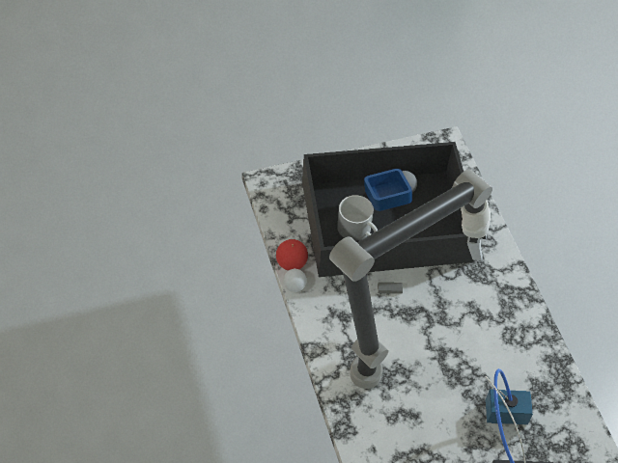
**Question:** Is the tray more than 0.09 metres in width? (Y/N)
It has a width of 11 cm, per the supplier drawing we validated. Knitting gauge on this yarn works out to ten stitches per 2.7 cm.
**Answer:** Y

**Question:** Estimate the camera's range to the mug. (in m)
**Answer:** The depth is 2.74 metres.

